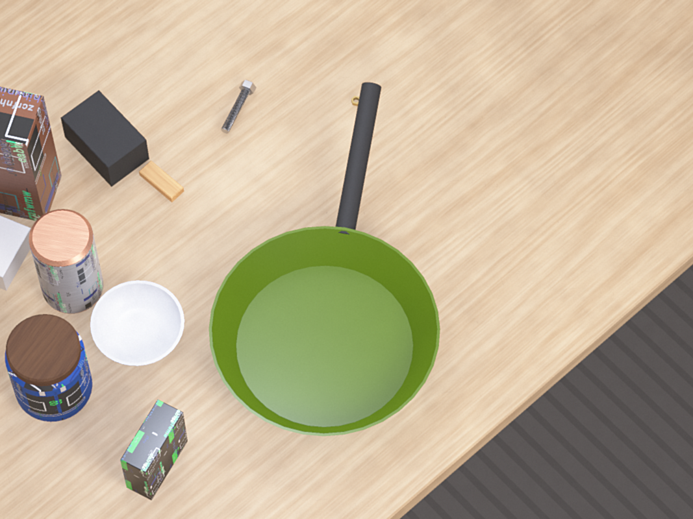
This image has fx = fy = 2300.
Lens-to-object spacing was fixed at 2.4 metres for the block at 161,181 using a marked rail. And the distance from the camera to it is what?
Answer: Based on your figure, 2.4 metres.
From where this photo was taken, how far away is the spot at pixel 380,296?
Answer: That's 2.35 metres.
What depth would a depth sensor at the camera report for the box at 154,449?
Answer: It's 2.2 metres away.
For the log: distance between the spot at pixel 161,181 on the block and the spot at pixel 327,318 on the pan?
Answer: Straight line: 0.23 metres.
